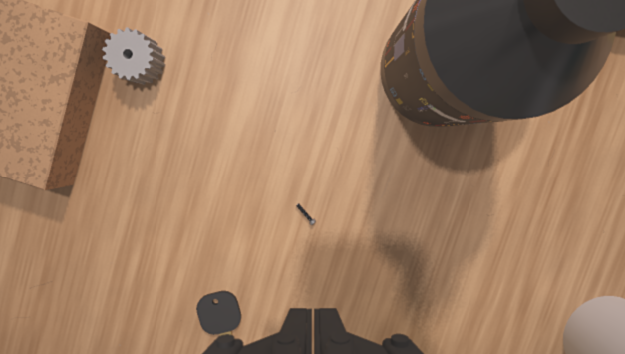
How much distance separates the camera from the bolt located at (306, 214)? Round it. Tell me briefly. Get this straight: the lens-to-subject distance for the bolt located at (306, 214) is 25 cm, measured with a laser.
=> Based on your figure, 25 cm.
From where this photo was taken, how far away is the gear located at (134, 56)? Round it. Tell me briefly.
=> 23 cm.
